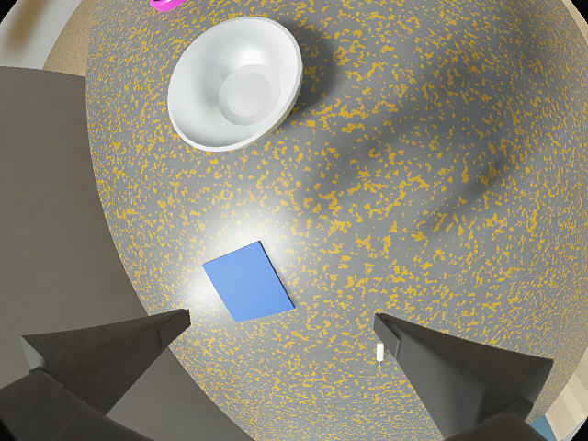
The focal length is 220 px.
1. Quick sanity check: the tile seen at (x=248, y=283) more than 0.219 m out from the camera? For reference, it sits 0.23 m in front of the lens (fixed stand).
yes
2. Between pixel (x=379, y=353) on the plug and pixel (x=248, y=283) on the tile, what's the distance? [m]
I get 0.173 m.
